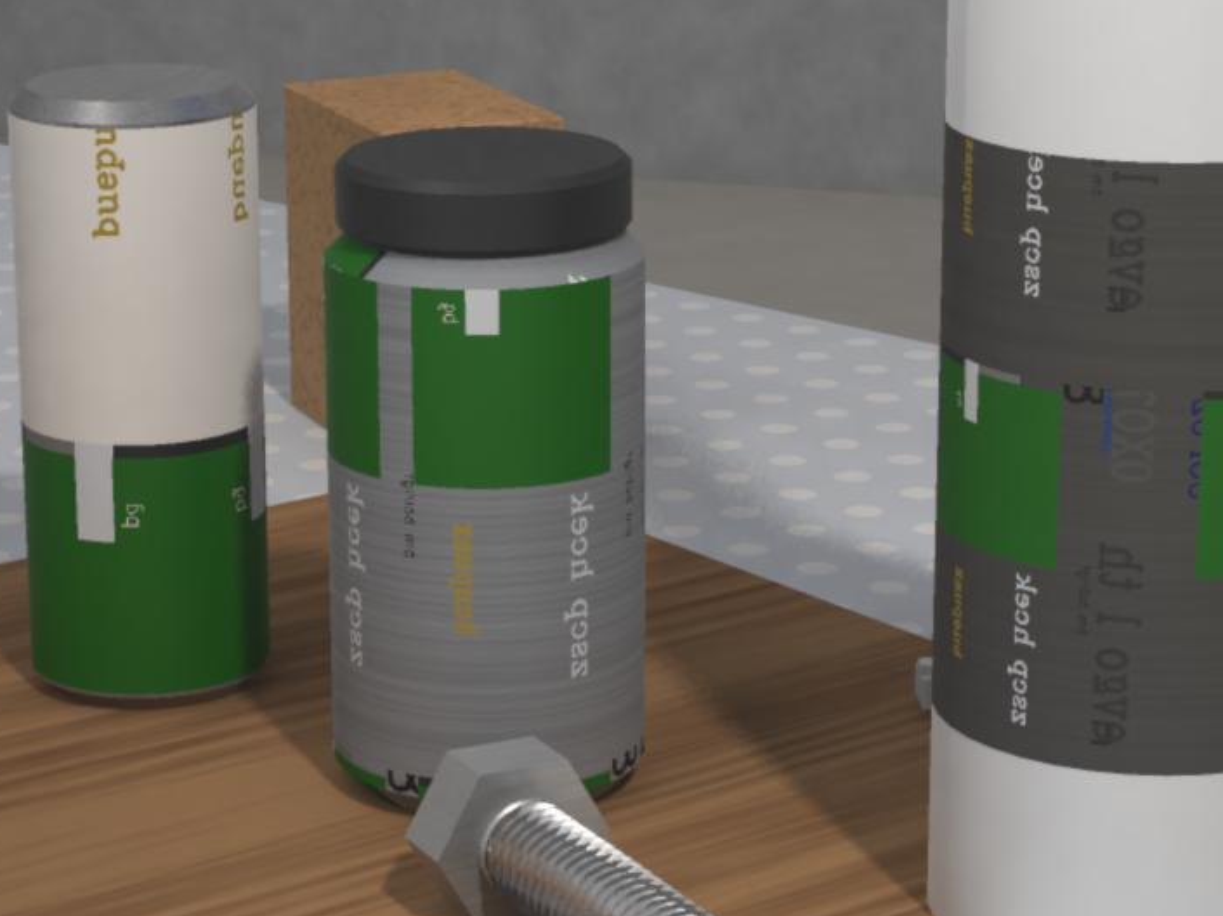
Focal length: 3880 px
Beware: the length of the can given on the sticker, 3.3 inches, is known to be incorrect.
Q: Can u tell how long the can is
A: Maybe 5.5 inches.
